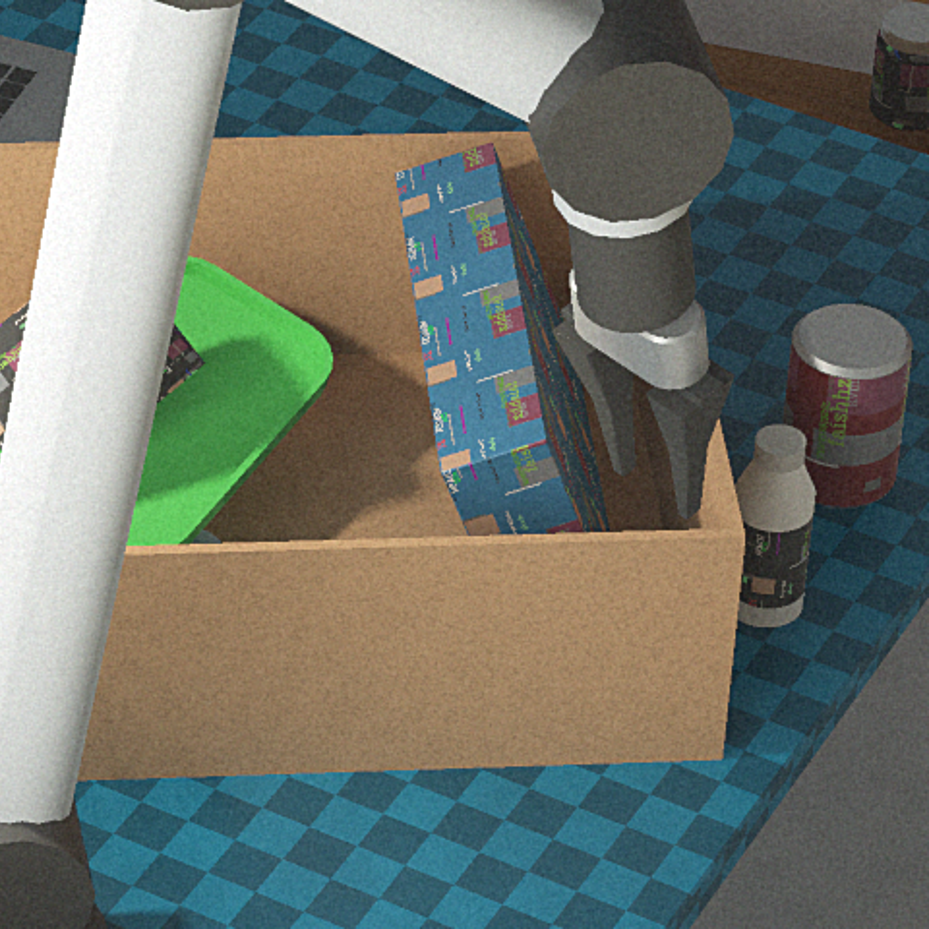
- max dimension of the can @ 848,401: 13 cm
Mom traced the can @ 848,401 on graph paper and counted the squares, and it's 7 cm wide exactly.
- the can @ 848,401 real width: 7 cm
